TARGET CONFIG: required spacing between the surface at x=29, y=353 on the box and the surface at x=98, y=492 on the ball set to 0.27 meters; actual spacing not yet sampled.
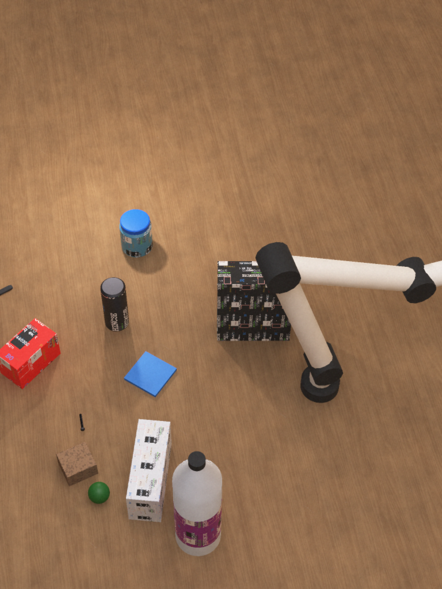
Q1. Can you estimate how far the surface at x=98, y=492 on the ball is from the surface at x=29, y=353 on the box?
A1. 0.34 meters or so.

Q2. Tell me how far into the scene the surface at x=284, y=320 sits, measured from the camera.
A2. Approximately 2.28 meters.

